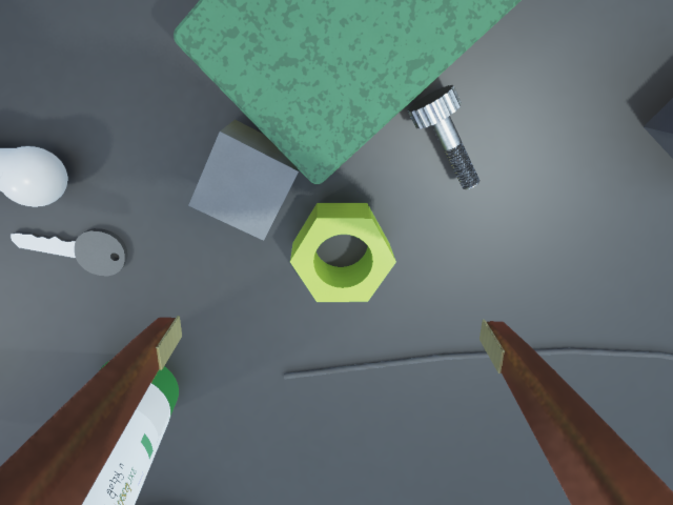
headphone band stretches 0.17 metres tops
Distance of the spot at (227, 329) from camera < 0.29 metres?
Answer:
yes
